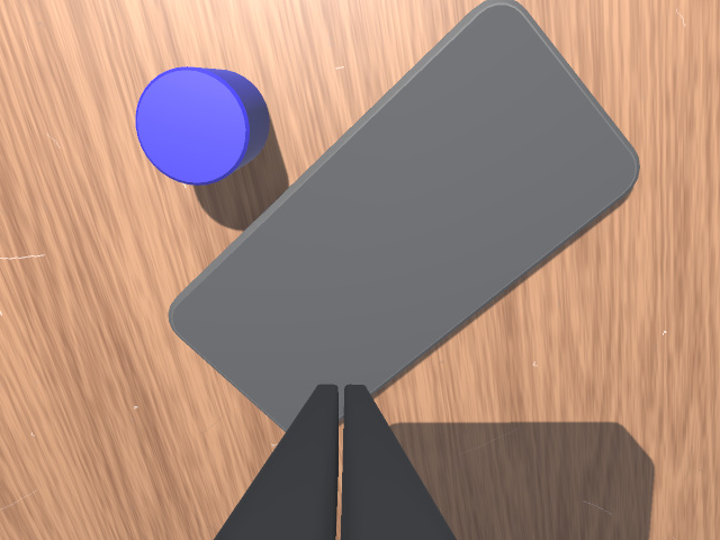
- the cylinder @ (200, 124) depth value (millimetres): 133
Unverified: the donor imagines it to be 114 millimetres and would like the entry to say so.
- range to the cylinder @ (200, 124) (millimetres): 133
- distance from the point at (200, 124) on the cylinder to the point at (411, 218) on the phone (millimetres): 65
